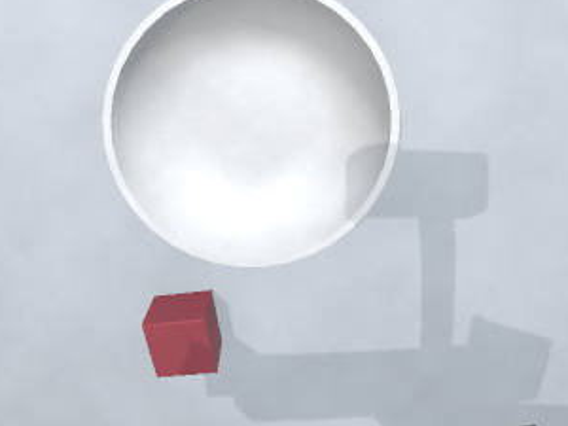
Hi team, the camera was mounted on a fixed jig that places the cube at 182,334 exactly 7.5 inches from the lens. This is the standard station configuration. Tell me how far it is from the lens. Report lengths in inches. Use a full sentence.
The cube at 182,334 is at a depth of 7.5 inches.

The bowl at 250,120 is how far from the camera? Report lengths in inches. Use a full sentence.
The camera sees the bowl at 250,120 at a depth of 7.4 inches.

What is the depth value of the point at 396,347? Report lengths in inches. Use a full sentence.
The camera sees the point at 396,347 at a depth of 8.9 inches.

